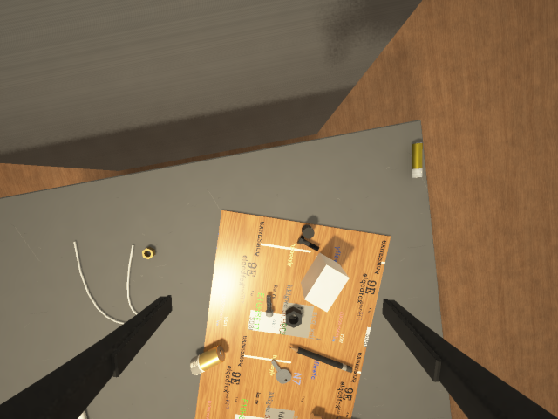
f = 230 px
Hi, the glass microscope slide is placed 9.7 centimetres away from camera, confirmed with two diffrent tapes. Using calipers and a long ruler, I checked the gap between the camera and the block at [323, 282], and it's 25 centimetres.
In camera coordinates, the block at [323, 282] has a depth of 25 centimetres.
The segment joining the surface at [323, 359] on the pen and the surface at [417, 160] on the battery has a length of 27.6 centimetres.
